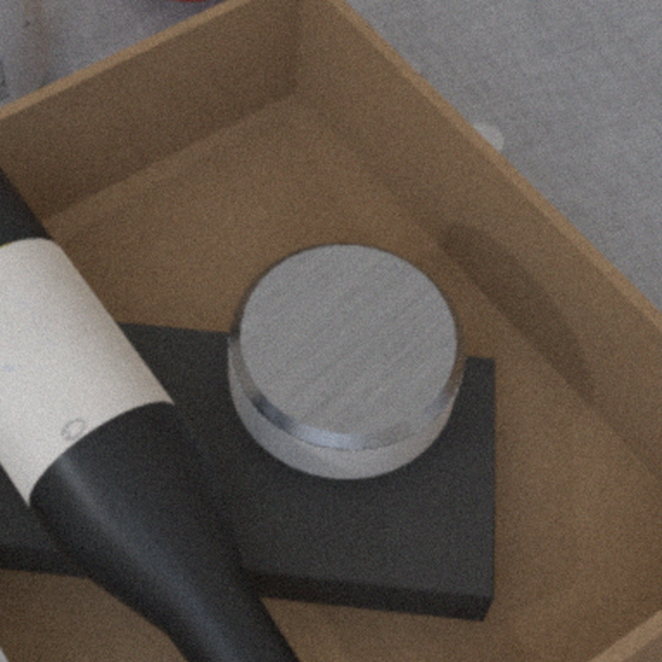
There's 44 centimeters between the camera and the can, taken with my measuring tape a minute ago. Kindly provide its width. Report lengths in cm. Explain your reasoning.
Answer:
Distance from the camera: about 44.0 cm (from the question)
Endpoints: (230, 361), (464, 361)
Apparent span = 464 - 230 = 234 px
Focal length: about 1350 px
Real span = distance from the camera * apparent span / focal length = 44.0 * 234 / 1350 = 7.6 cm
